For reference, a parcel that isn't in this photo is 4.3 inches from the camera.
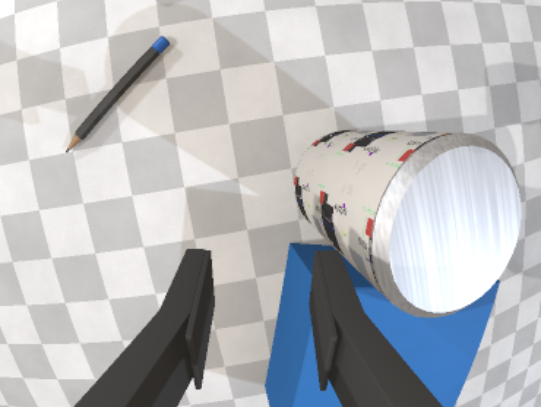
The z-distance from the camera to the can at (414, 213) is 4.2 inches.
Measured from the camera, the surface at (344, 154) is 6.2 inches away.
